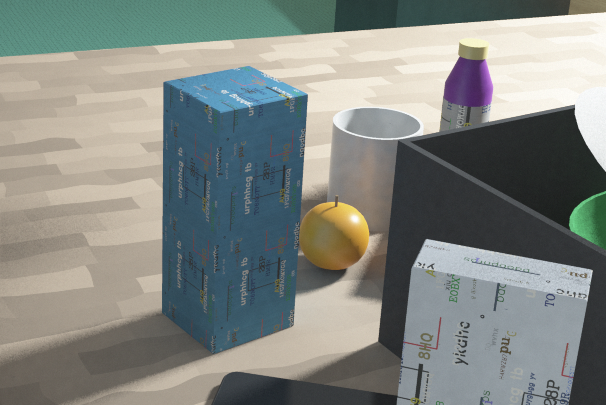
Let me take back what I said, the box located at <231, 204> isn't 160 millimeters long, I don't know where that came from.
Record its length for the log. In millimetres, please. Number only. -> 212
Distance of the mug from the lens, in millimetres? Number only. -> 1056
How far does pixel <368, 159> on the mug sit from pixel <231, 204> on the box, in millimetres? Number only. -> 253
